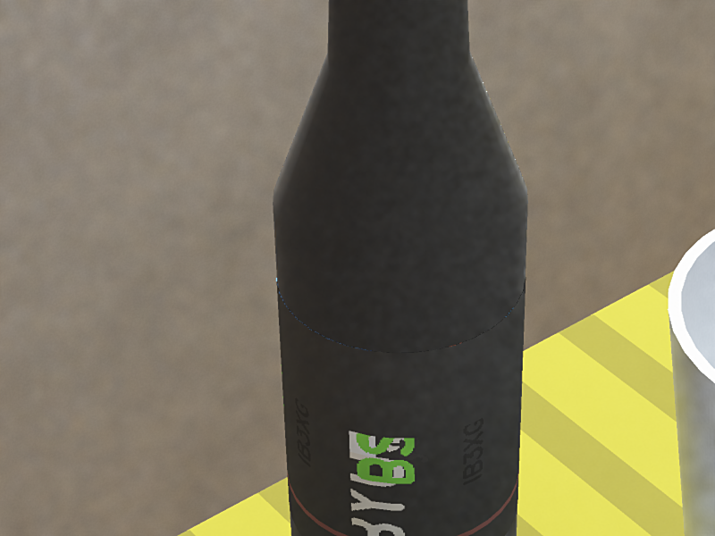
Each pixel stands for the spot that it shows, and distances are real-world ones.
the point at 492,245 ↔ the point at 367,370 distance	43 millimetres.
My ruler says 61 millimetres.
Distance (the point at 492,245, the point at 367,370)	61 millimetres.
